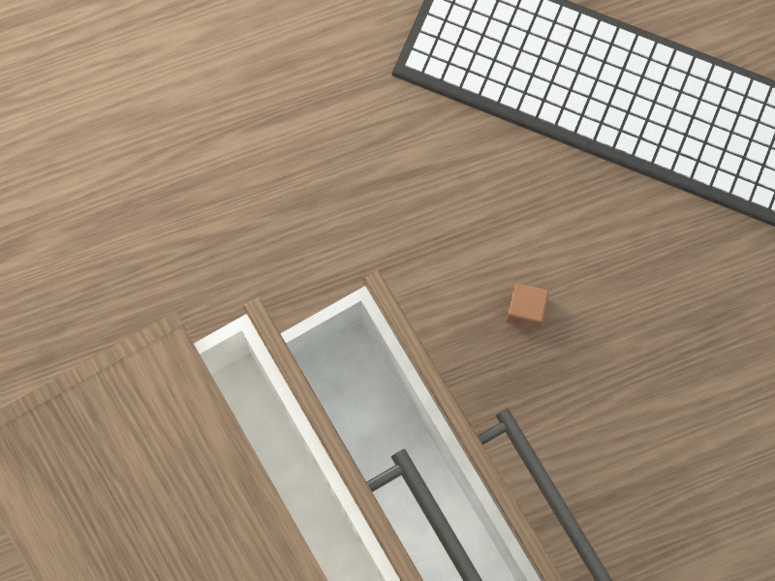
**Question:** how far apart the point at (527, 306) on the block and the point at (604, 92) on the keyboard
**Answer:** About 0.22 m.

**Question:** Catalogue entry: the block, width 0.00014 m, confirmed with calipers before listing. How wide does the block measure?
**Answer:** That 0.00014 m doesn't fit this picture. I'd estimate 0.03 m.

